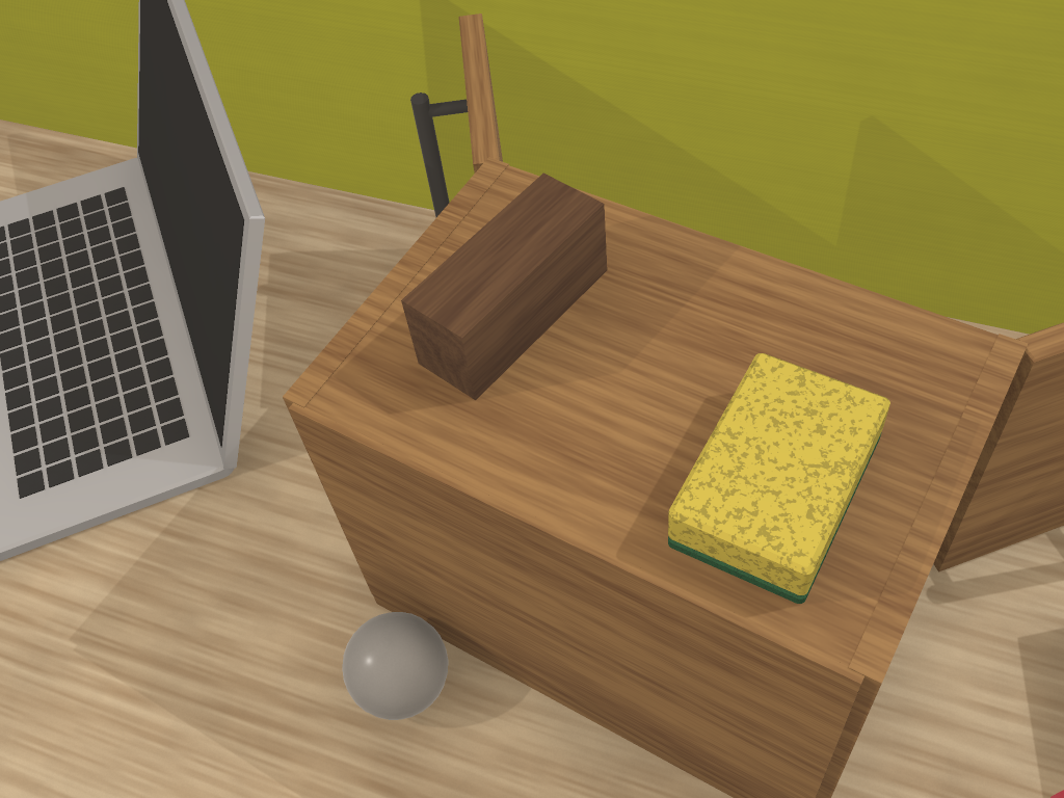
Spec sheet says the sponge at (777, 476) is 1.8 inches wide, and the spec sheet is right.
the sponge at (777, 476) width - 1.8 inches
